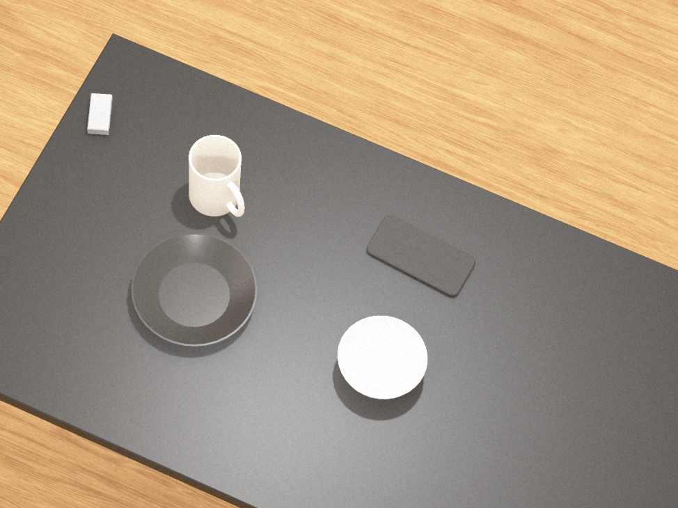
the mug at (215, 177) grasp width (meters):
0.08
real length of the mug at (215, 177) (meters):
0.13
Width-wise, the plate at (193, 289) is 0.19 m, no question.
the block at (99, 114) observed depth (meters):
2.92
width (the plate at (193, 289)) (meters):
0.19
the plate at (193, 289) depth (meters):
2.82
